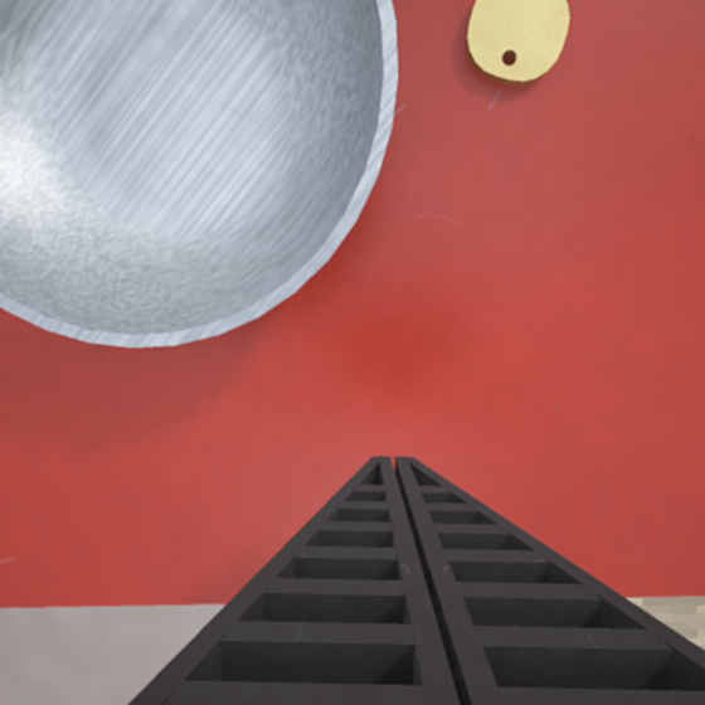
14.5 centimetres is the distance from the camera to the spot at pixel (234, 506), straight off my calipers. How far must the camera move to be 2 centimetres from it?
12.5 centimetres.
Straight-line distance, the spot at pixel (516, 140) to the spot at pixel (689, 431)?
9.5 centimetres.
